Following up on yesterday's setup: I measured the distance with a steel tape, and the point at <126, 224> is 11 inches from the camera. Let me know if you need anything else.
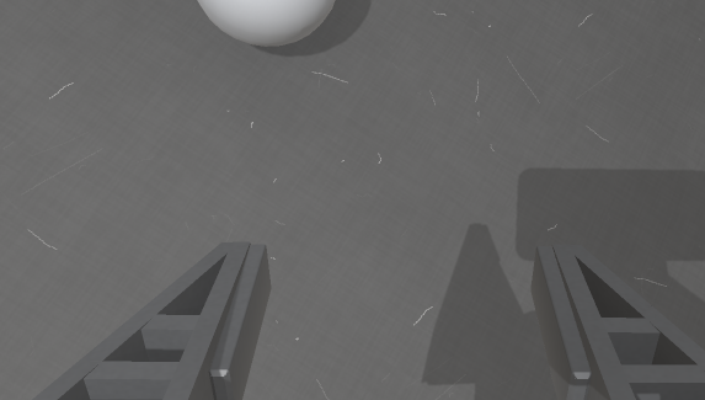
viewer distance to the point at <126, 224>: 11 inches
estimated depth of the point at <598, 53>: 13.3 inches
